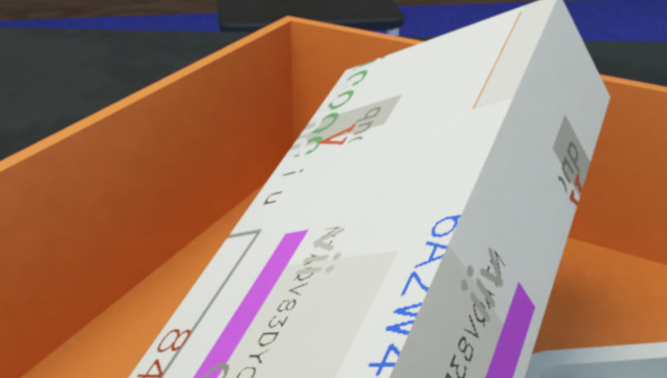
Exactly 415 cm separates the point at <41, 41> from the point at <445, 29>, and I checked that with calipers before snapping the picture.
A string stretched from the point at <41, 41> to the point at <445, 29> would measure 415 cm.
